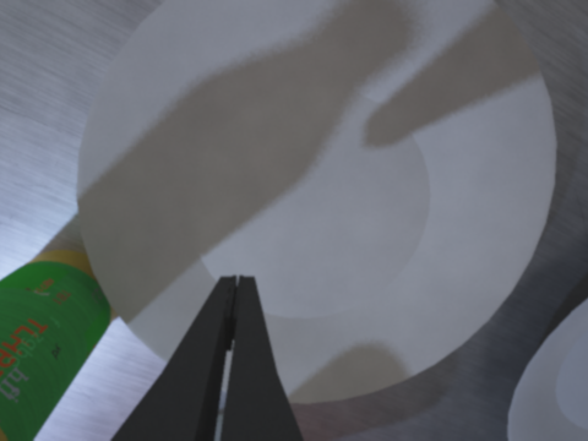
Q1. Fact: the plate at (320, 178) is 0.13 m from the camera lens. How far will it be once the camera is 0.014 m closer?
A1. 0.116 m

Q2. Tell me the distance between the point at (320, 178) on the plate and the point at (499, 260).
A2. about 0.087 m

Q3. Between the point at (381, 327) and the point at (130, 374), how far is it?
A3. about 0.137 m

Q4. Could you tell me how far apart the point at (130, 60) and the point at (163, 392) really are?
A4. about 0.099 m

